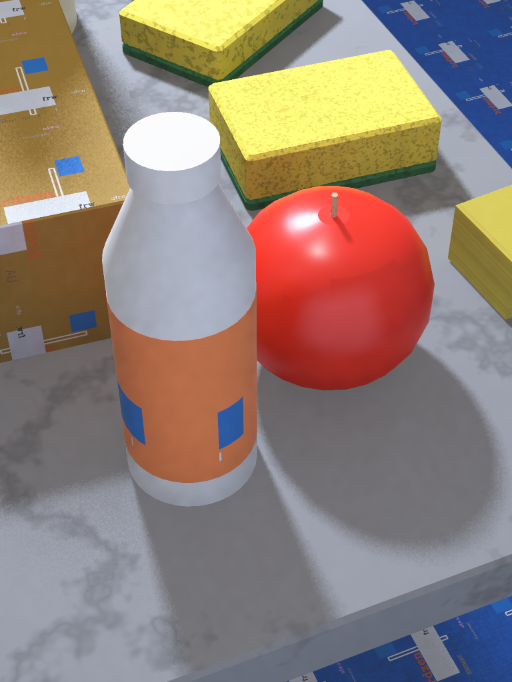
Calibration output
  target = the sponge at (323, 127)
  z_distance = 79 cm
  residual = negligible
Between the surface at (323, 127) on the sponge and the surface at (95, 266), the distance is 19.7 cm.
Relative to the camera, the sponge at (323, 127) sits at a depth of 79 cm.
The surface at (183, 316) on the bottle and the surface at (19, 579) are 16.9 cm apart.
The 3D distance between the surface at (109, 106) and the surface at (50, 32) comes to 12.1 cm.
